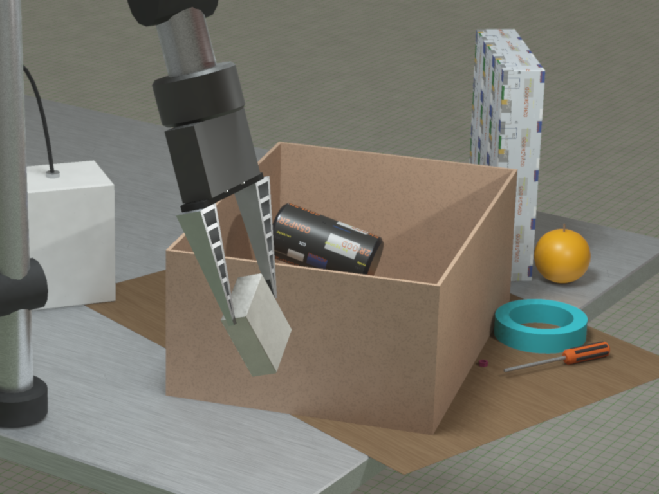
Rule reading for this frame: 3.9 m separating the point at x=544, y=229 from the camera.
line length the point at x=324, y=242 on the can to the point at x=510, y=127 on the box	0.45 m
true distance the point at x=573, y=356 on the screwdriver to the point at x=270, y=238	0.91 m
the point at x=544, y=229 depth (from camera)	3.9 m
